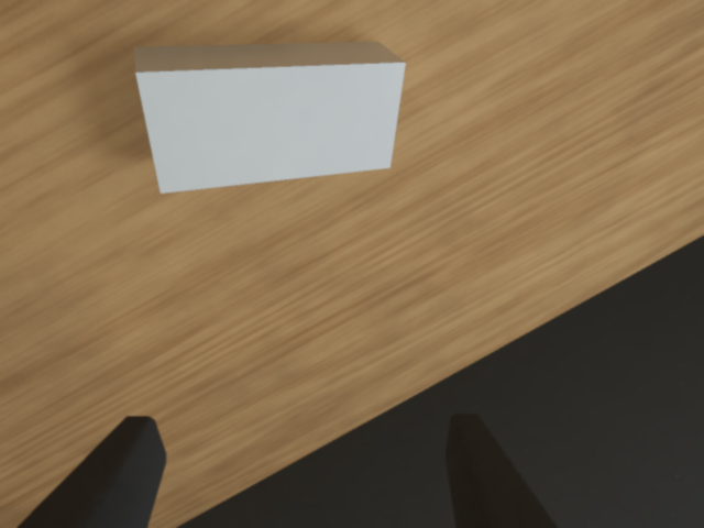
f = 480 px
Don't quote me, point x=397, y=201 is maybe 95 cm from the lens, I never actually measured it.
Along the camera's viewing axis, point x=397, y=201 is 30.8 cm out.
